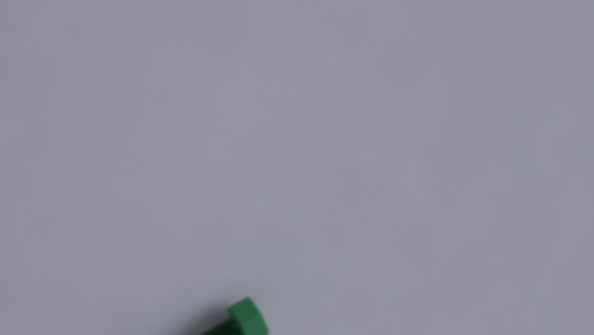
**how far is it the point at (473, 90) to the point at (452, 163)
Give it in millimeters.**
Around 18 millimeters

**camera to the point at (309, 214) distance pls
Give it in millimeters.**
Around 172 millimeters

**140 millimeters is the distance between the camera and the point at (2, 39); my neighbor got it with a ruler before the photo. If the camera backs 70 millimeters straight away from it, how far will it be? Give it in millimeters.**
210 millimeters

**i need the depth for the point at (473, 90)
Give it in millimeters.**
Around 186 millimeters

